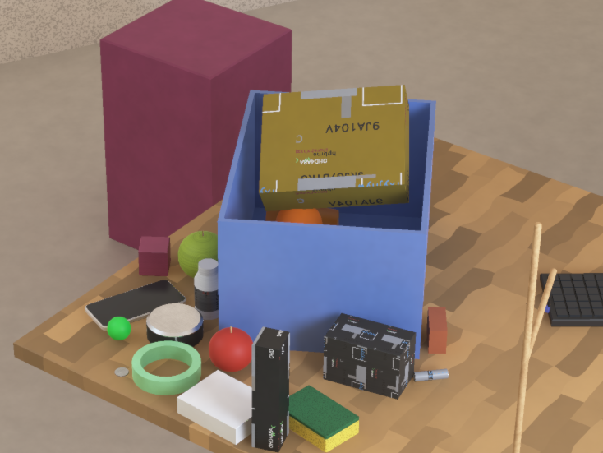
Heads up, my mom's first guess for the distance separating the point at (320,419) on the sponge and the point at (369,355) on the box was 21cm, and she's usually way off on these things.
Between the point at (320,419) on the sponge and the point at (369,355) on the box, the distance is 13cm.
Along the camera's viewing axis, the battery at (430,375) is 274cm out.
